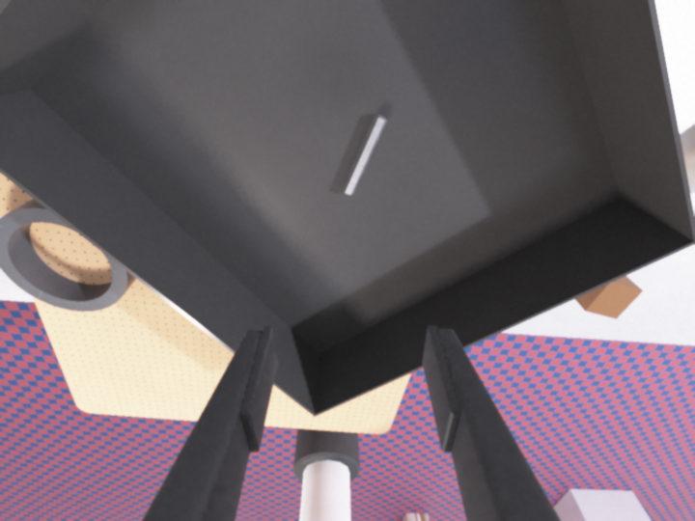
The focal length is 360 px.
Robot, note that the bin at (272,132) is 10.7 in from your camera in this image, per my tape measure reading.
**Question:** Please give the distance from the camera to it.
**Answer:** 10.7 in

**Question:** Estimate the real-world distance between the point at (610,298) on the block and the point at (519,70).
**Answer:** 8.7 in

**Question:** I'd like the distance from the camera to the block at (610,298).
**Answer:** 13 in

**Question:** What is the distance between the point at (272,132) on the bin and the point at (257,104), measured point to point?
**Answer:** 0.9 in

